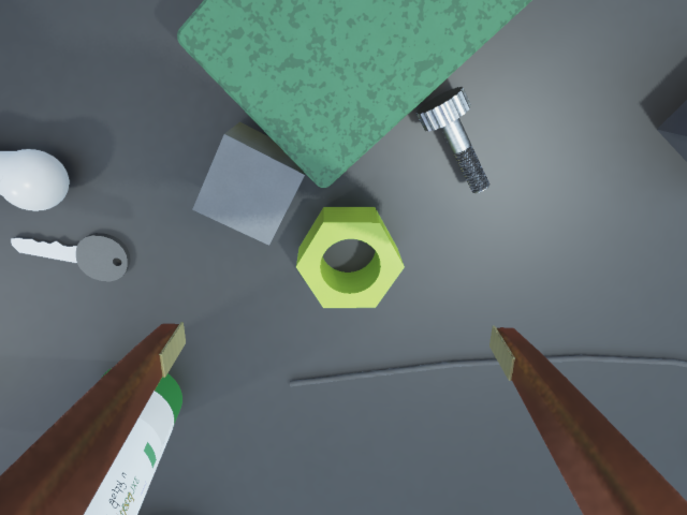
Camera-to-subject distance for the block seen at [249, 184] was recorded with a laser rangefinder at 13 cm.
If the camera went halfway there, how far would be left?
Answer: 6.5 cm
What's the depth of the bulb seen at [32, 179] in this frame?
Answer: 13.5 cm
